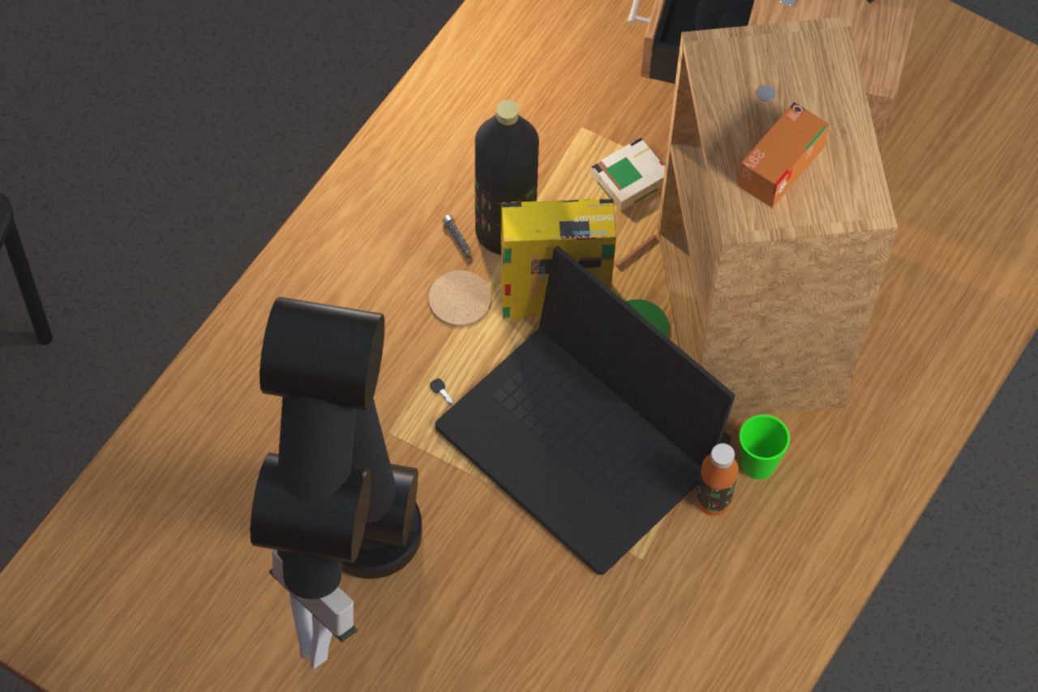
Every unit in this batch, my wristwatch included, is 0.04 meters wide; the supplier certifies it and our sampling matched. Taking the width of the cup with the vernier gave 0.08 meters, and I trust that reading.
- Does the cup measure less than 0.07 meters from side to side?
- No.
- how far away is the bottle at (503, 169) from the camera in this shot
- About 3.96 meters.
